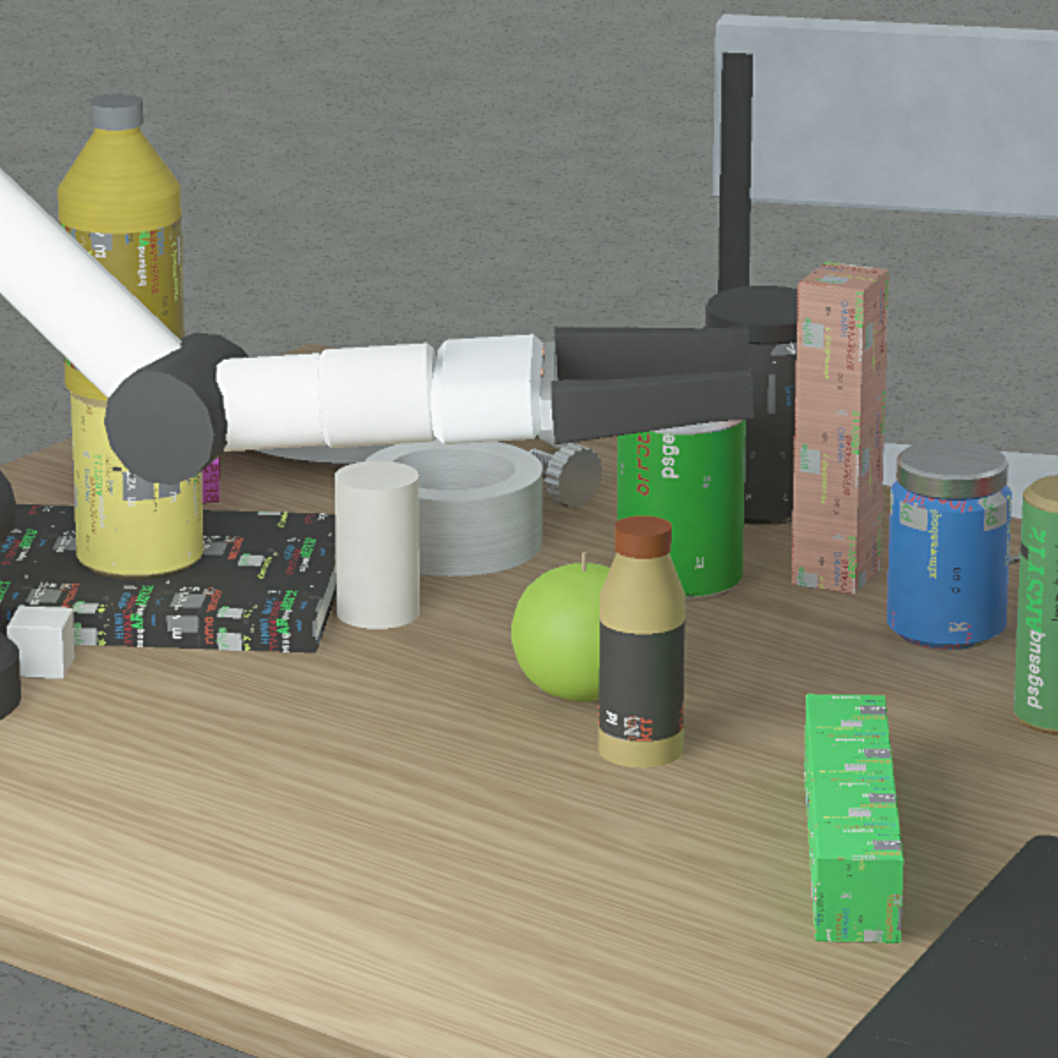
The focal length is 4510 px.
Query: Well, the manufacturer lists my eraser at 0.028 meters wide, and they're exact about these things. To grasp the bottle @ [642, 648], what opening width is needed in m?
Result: 0.04 meters
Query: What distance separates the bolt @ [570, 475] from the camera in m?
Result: 2.76 meters
